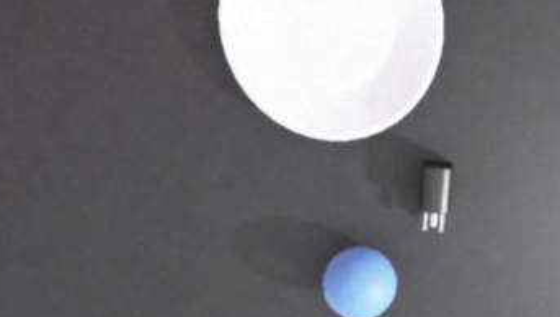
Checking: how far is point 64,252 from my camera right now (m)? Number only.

0.499

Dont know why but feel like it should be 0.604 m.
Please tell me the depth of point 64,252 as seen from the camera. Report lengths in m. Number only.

0.499

